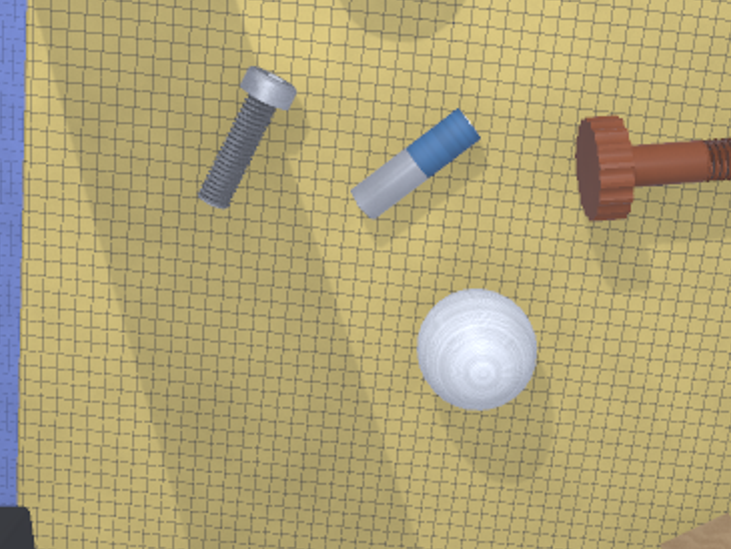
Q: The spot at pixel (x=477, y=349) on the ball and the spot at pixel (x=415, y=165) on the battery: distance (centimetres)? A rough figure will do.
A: about 9 centimetres
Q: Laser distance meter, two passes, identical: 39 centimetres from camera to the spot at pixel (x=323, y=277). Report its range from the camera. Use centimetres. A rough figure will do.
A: 39 centimetres
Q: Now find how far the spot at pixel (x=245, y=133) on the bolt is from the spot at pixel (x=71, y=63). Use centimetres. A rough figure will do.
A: about 9 centimetres
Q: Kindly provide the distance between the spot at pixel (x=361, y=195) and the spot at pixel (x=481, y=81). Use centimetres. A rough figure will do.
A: about 8 centimetres
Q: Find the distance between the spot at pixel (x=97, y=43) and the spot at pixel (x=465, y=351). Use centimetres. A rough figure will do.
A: about 23 centimetres
